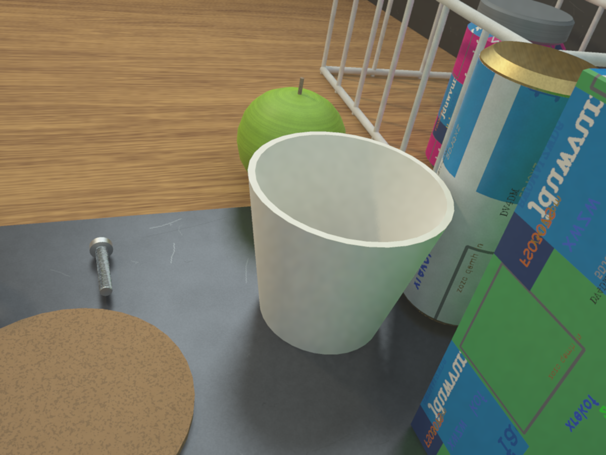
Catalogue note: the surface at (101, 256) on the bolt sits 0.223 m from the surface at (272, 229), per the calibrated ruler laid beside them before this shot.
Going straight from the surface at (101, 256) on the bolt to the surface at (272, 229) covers 0.223 m.
